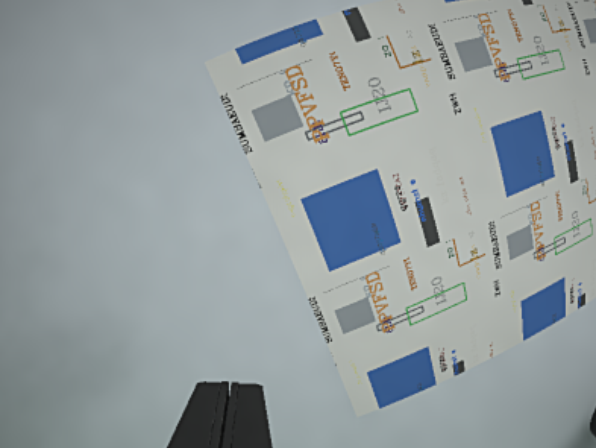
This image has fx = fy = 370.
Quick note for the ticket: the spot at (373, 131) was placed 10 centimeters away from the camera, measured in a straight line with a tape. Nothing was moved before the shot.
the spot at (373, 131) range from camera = 10 centimeters
